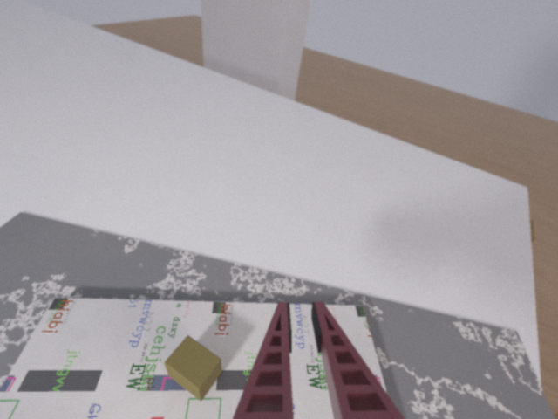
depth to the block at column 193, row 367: 16.4 centimeters.
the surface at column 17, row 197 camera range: 28.8 centimeters.
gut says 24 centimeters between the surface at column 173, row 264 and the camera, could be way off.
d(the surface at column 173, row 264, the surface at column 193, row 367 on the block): 10.5 centimeters.
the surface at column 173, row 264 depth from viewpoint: 25.1 centimeters.
